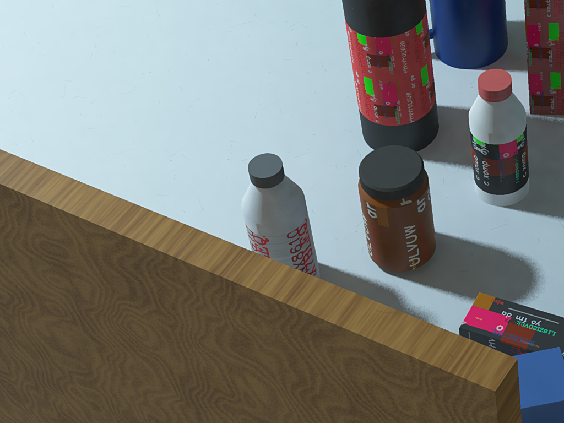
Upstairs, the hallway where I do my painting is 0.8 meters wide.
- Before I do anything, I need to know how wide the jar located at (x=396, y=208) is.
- about 0.06 meters
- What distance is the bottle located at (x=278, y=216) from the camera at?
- about 1.38 meters
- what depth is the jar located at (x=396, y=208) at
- about 1.39 meters
